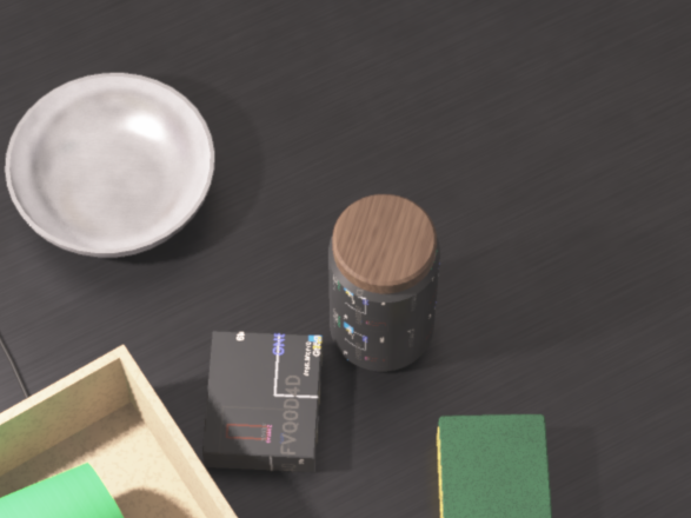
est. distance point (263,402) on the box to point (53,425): 0.14 m
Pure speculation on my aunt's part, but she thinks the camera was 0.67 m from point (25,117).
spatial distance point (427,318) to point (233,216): 0.18 m
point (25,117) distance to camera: 1.41 m
